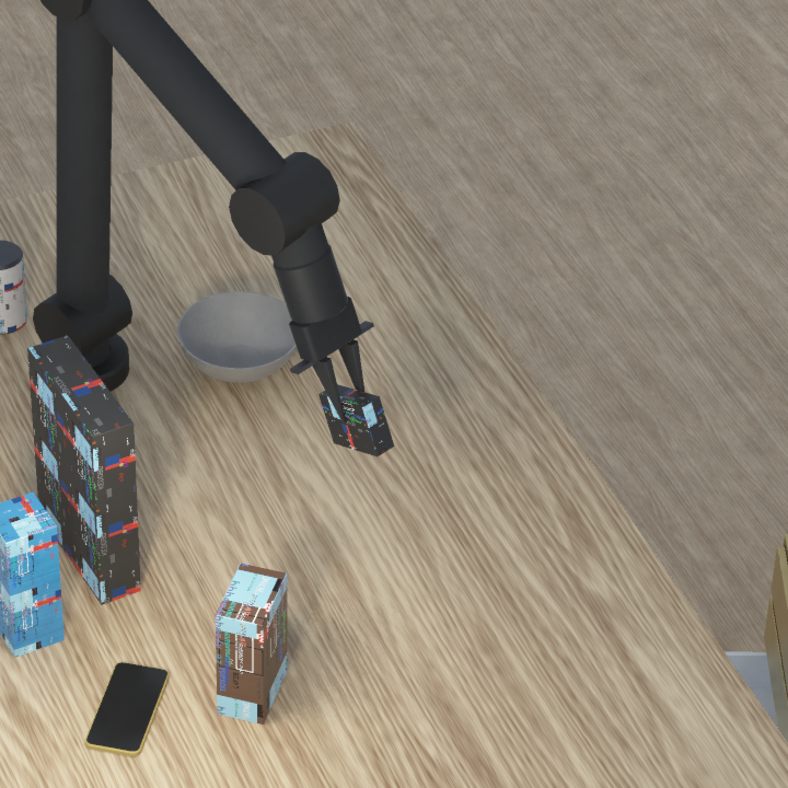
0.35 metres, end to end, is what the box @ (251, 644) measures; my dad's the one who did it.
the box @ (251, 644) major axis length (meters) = 0.35
